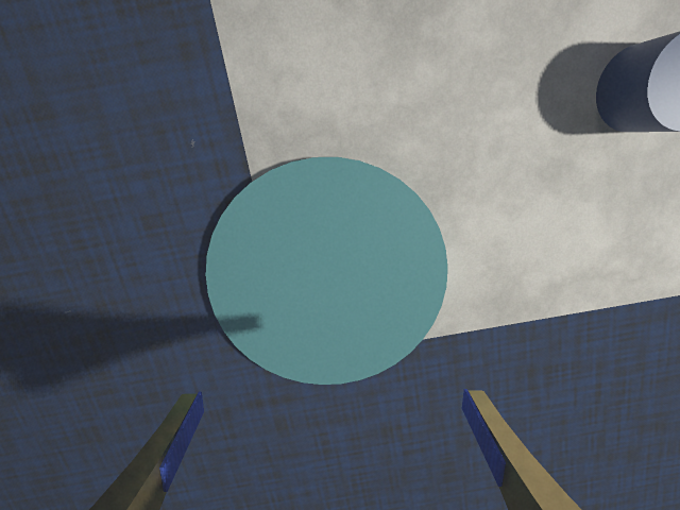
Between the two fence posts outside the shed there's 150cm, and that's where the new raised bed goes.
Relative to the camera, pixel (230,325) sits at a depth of 16.4cm.
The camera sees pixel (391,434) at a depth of 19cm.
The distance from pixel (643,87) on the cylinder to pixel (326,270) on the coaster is 12.5cm.
